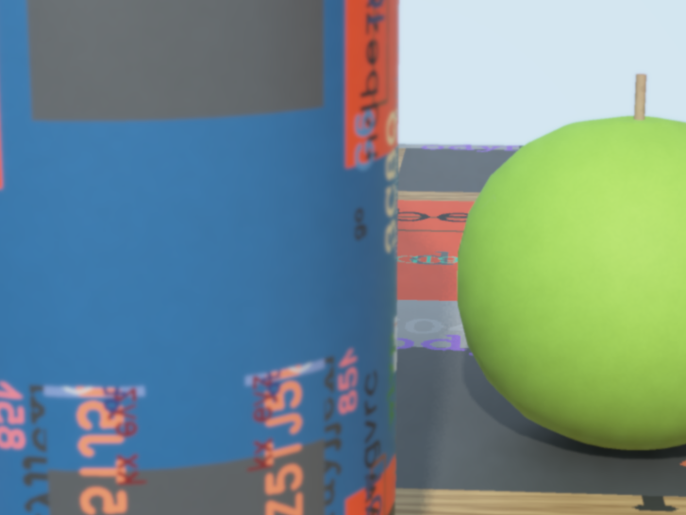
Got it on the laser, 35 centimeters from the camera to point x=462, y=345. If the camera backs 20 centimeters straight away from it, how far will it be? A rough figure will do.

55 centimeters

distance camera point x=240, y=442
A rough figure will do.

Approximately 16 centimeters

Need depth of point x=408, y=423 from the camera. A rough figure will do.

Approximately 30 centimeters

